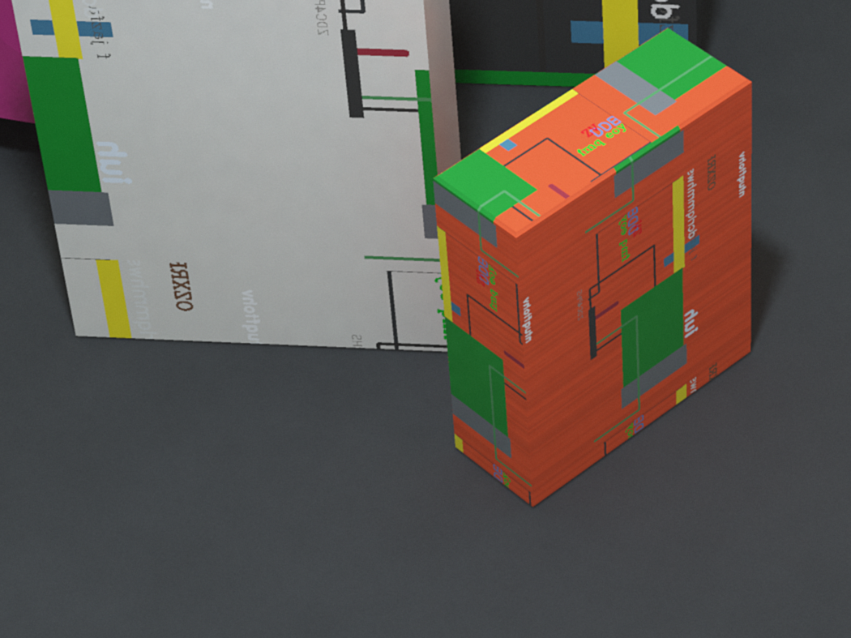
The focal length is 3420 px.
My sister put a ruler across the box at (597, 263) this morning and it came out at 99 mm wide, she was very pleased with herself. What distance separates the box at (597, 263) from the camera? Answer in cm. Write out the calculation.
Real span ≈ 9.9 cm (from the question)
Endpoints: (449, 366), (750, 151)
Apparent span = √((750 - 449)² + (366 - 151)²) = 370 px
Depth = focal length · real span / apparent span = 3420 · 9.9 / 370 = 91.5 cm
